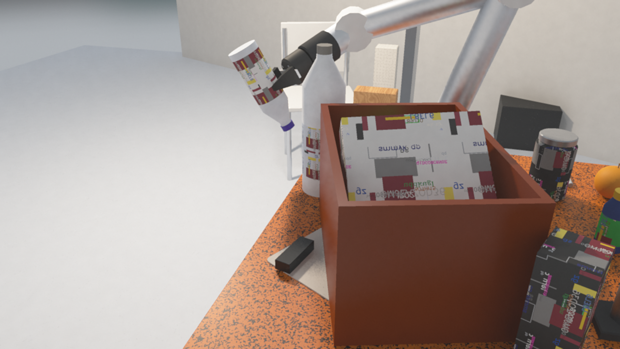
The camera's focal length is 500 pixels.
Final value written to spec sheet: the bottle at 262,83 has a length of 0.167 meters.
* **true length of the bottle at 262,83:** 0.167 meters
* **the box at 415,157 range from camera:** 0.562 meters
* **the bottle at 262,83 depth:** 0.841 meters
